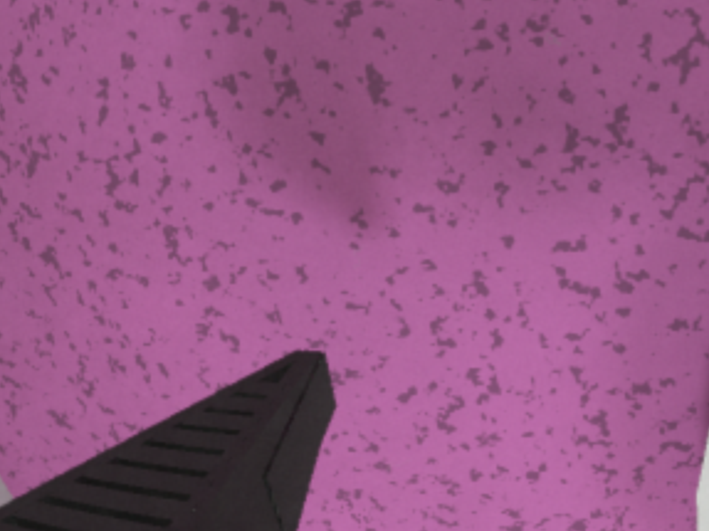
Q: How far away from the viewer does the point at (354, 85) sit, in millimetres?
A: 142
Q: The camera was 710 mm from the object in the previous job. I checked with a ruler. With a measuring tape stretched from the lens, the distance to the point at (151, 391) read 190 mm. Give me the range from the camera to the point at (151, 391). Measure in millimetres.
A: 190
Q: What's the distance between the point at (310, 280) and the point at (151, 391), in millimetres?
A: 57
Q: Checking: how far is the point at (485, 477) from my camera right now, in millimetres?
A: 178
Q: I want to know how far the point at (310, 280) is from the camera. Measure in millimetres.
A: 163
